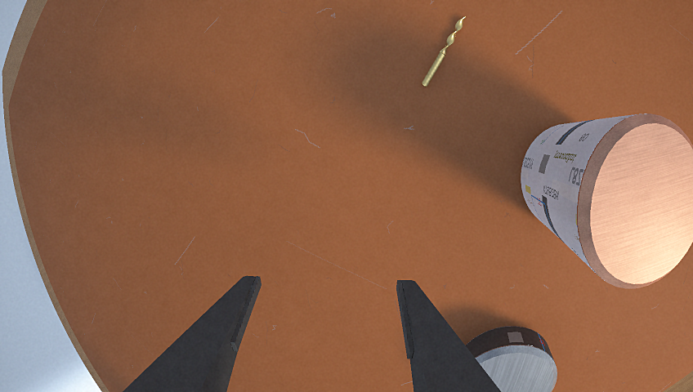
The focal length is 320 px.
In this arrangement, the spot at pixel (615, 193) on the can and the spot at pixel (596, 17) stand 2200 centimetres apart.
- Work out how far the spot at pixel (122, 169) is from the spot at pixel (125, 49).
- 15.2 centimetres
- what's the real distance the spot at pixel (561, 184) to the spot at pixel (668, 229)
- 5.5 centimetres
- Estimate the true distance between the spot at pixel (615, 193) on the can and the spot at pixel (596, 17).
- About 17 centimetres, going by the photo. Is 2200 centimetres a typo?
